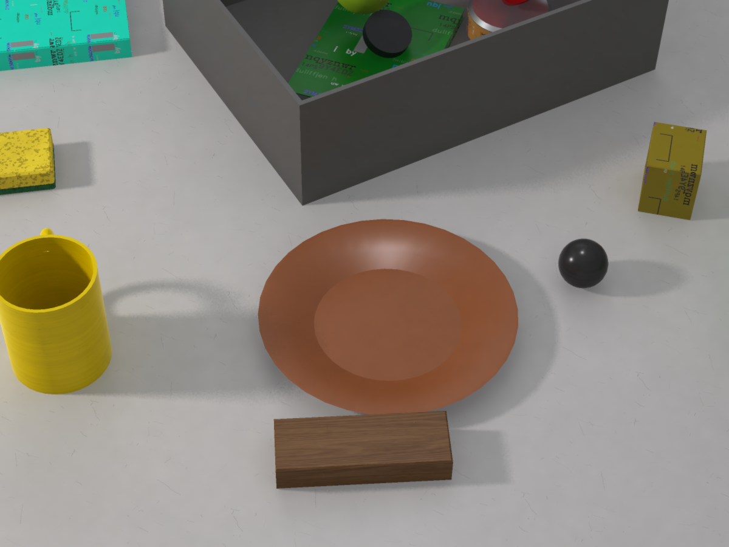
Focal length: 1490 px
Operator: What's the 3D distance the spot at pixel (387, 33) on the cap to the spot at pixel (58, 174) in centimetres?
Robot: 35.1 cm
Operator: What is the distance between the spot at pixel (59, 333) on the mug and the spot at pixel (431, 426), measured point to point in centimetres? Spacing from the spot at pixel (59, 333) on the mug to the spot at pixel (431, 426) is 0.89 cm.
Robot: About 29.7 cm, going by the photo. Is 0.89 cm a typo?
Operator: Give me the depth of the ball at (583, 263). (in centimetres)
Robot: 126.2 cm
